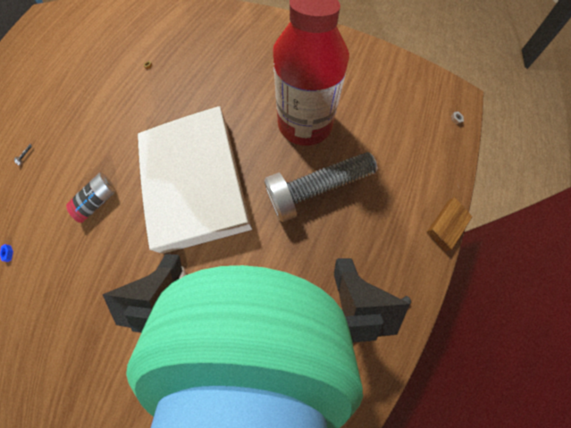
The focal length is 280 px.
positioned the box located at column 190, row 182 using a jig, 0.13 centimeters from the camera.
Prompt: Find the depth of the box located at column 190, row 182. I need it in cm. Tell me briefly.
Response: 0.13 centimeters can't be right. It looks like about 21.8 centimeters.

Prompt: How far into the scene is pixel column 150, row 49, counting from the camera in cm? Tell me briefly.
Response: Estimated at 29.8 centimeters.

